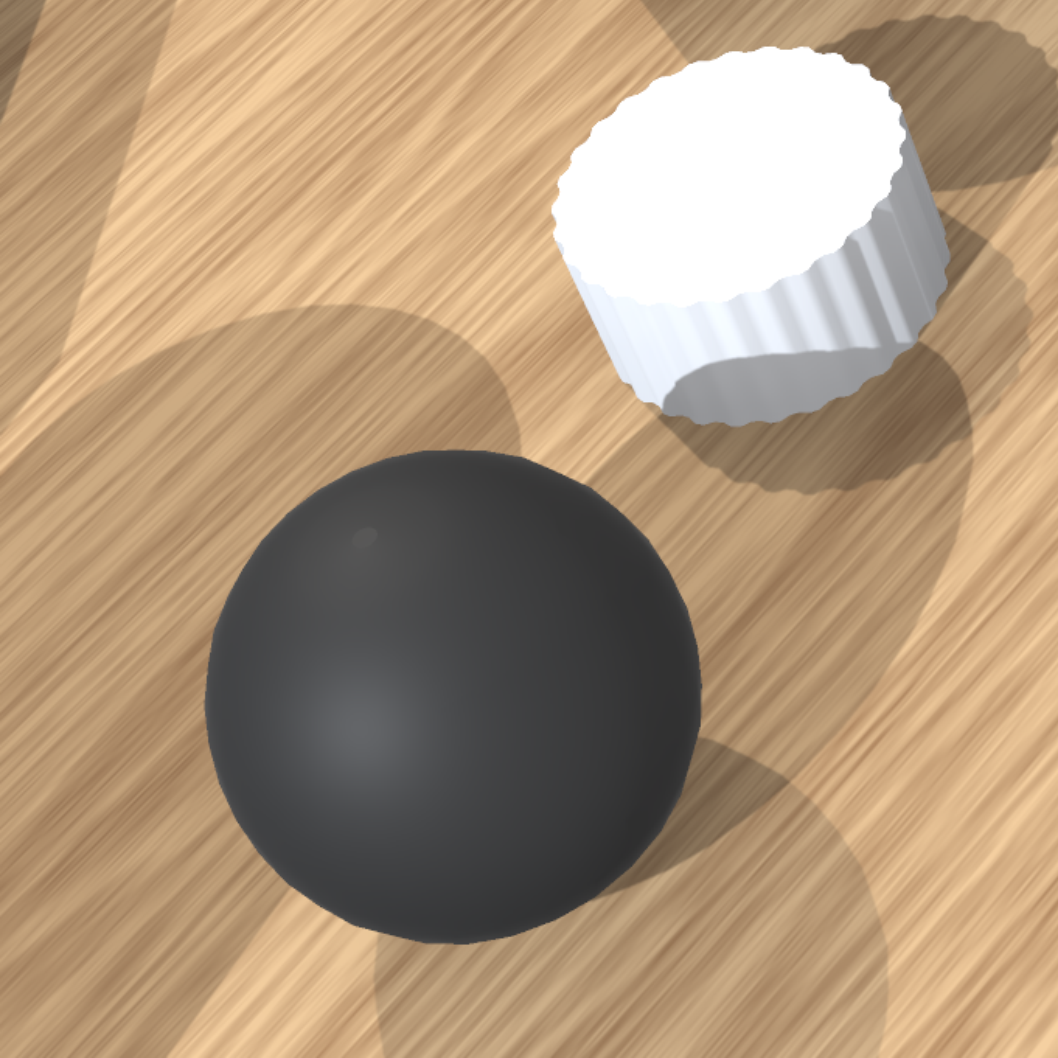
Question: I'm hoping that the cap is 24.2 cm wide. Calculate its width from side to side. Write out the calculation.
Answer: Distance from the camera ≈ 44.7 cm
Opposite edges: (589, 312), (919, 162)
Size in pixels = √((919 − 589)² + (312 − 162)²) = 362 px
Focal length ≈ 3390 px
Real size = distance from the camera × size in pixels ÷ focal length = 44.7 × 362 ÷ 3390 = 4.8 cm
